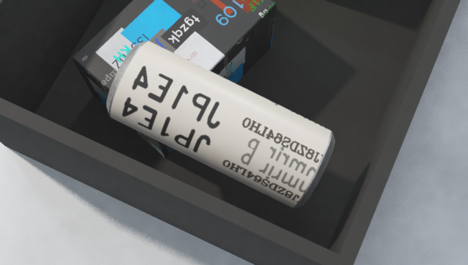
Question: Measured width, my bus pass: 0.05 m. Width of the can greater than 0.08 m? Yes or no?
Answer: No.

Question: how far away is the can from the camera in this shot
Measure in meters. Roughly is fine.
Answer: 0.36 m.

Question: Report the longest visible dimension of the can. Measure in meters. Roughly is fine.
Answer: 0.13 m.

